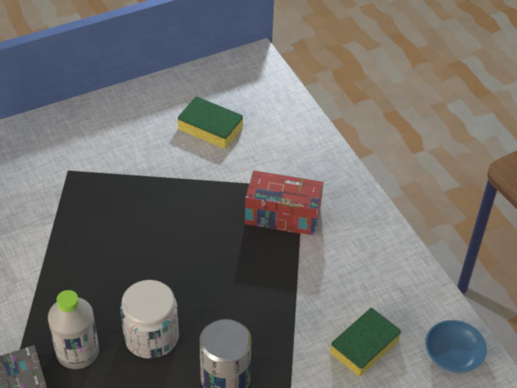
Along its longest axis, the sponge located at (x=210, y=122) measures 0.11 m.
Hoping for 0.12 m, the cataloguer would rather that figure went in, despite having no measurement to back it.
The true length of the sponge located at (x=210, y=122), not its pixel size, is 0.11 m.
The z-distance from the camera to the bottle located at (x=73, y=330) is 1.48 m.
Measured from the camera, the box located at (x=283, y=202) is 1.69 m away.
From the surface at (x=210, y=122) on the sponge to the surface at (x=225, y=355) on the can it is 0.55 m.
